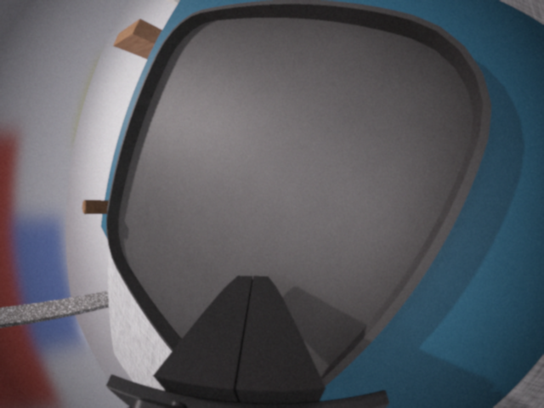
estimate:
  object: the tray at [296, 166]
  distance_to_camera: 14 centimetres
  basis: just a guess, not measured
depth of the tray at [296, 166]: 11.4 centimetres
